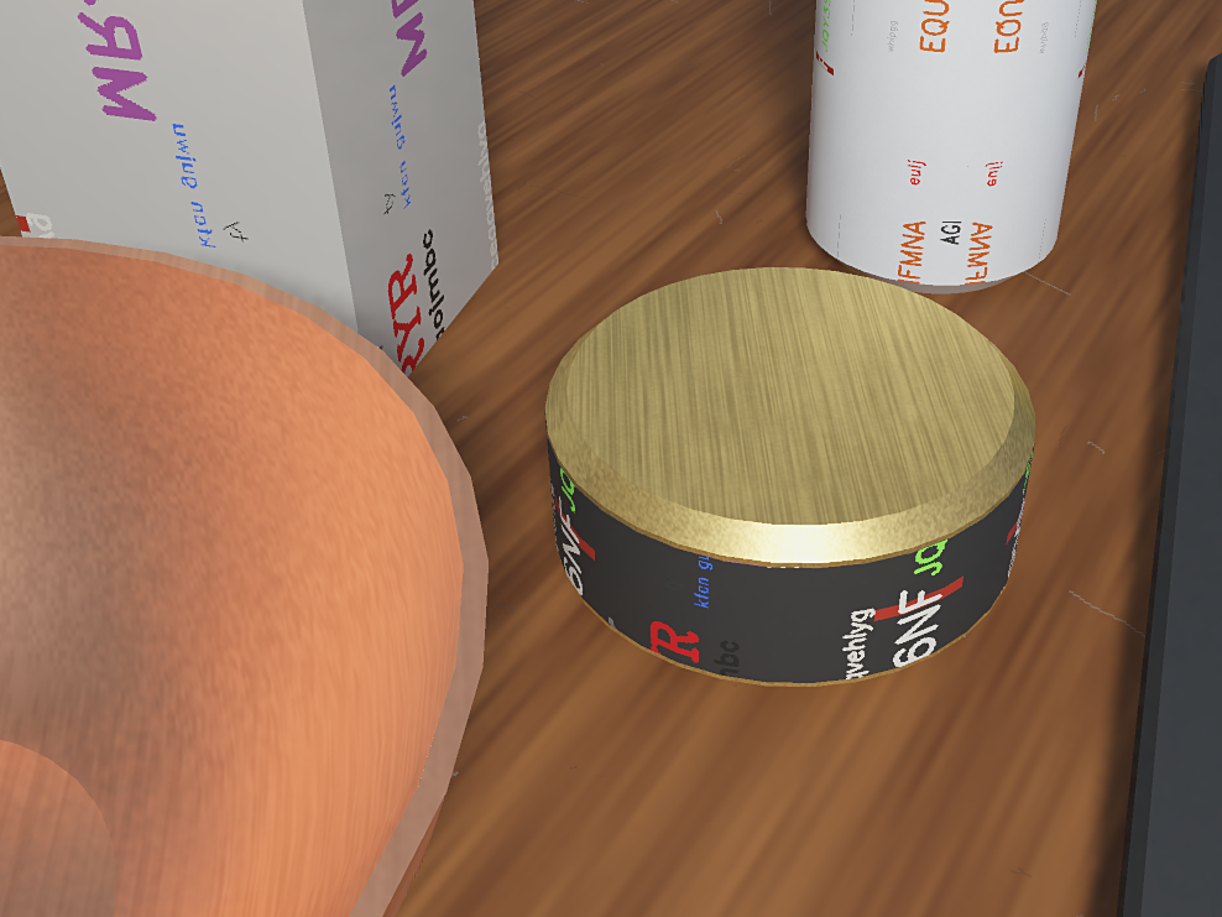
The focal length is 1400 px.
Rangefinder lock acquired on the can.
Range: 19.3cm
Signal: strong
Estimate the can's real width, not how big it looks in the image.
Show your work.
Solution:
Distance from the camera ≈ 19.3 cm, as given
Edge pixels: (551, 477), (1028, 477)
Span in pixels = 1028 - 551 = 477 px
Actual span = distance from the camera · span in pixels / focal length = 19.3 · 477 / 1400 = 6.6 cm
